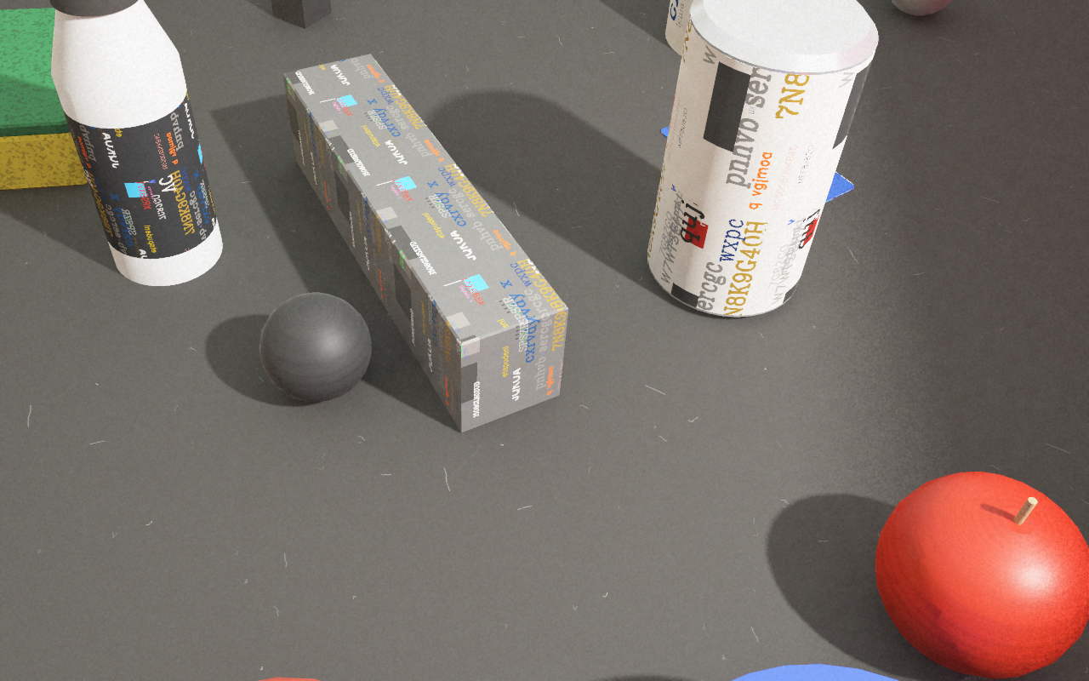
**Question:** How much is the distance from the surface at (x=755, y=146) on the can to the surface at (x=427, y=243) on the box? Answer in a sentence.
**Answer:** Between the surface at (x=755, y=146) on the can and the surface at (x=427, y=243) on the box, the distance is 0.122 meters.

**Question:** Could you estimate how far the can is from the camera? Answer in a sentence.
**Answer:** The camera is separated from the can by 0.35 meters.

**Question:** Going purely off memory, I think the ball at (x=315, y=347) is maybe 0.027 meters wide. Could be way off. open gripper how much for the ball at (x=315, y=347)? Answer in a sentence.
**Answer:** Width-wise, the ball at (x=315, y=347) comes in at 0.039 meters.

